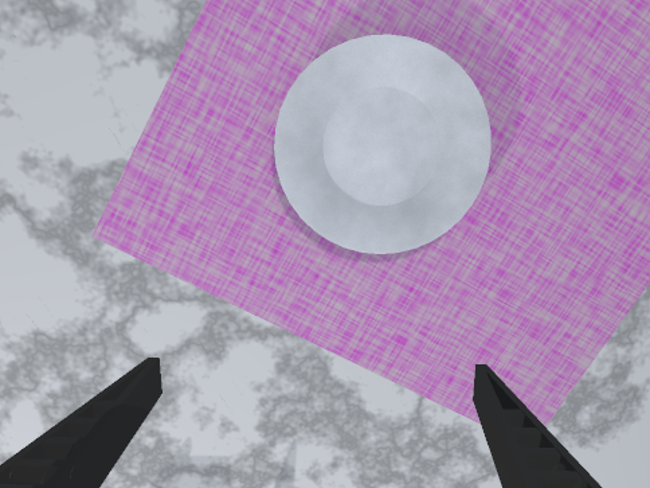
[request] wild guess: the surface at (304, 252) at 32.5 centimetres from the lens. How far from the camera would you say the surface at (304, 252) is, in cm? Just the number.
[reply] 39
